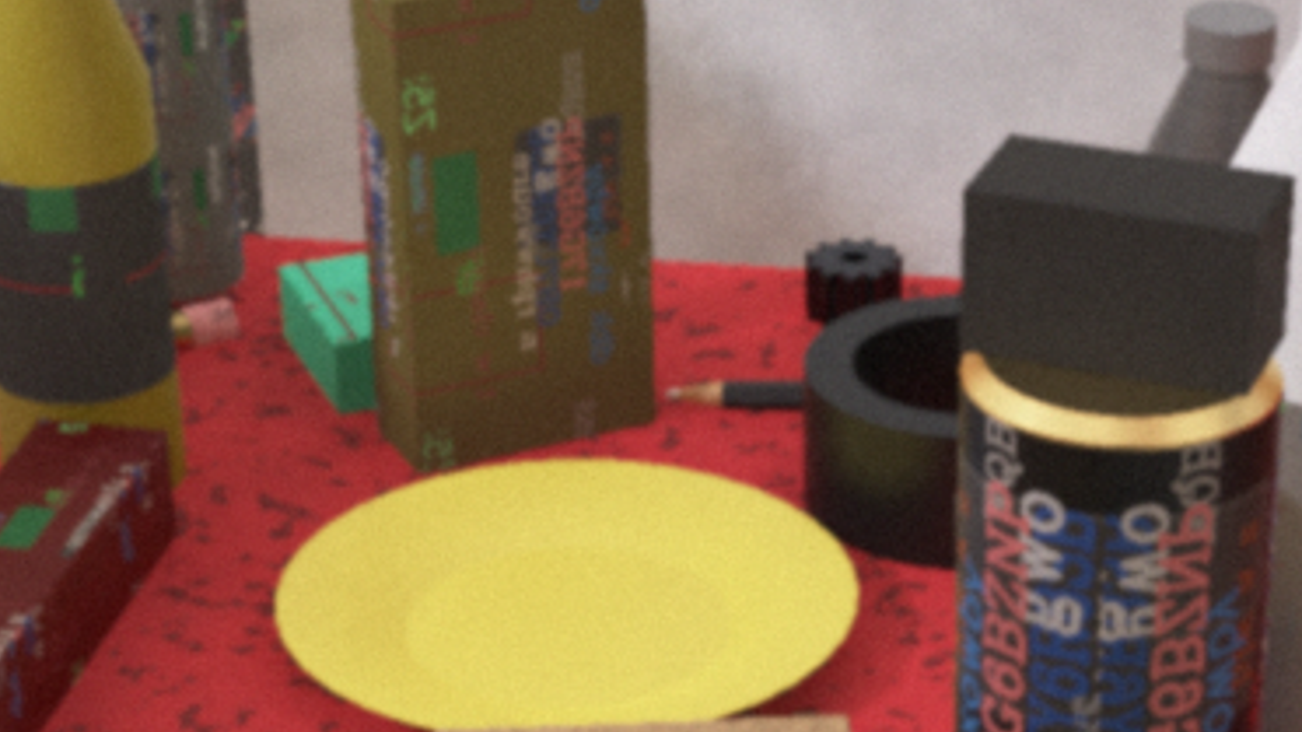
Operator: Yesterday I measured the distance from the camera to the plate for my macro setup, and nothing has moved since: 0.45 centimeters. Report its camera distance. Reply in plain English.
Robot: Roughly 124.9 centimeters. The 0.45 centimeters figure must have the wrong number or unit.
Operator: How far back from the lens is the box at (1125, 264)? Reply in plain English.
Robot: Its depth is about 78.5 centimeters.
